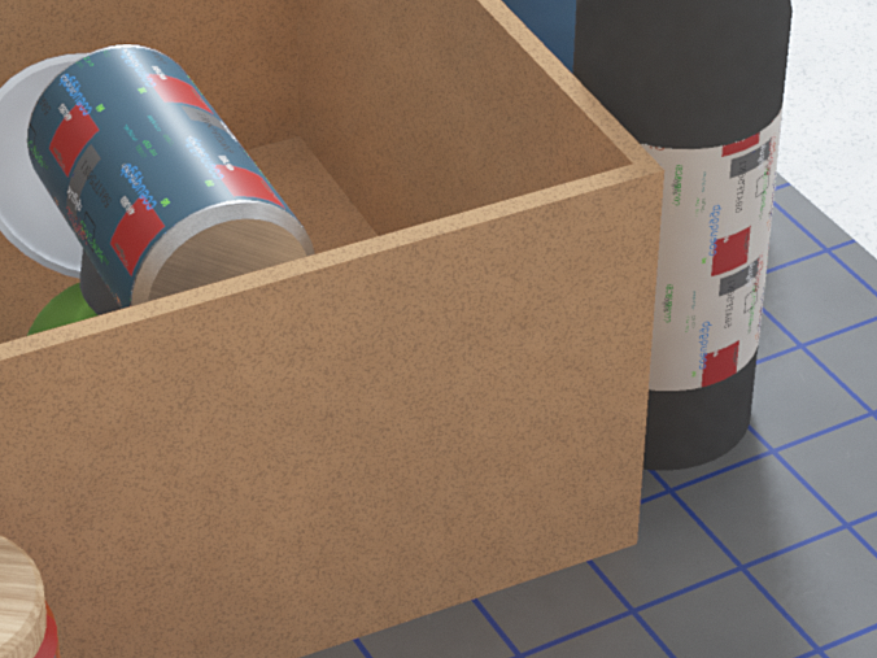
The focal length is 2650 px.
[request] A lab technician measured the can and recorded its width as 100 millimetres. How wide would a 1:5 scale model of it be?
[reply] 20 millimetres
